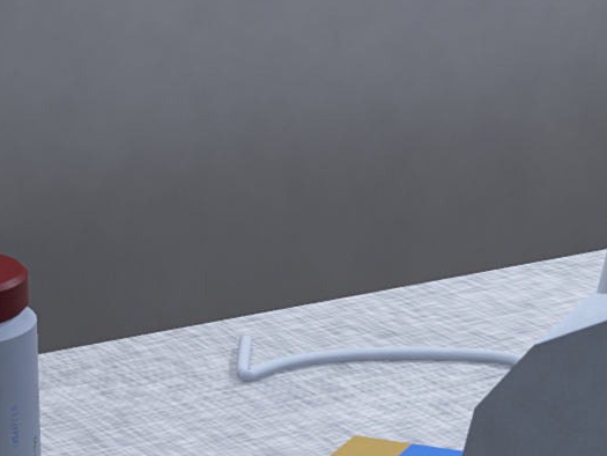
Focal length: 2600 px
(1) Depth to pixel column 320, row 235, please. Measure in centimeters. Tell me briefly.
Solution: It's about 151.6 centimeters away.
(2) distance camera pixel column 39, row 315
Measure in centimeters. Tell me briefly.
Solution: Estimated at 142.7 centimeters.
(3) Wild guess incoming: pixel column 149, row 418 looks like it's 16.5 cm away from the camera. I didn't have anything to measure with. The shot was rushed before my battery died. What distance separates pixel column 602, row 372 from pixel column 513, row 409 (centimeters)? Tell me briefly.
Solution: Looks like 2.4 centimeters.
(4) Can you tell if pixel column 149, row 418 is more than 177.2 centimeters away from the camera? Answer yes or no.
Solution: no
